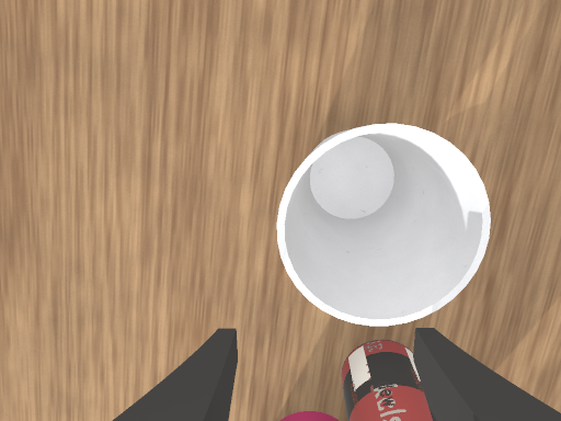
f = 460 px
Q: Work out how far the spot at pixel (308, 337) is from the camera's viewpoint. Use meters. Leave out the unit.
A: 0.308
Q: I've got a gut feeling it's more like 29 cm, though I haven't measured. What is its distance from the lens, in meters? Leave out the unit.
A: 0.308
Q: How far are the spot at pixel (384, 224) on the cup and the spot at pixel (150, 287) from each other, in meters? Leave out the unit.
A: 0.157
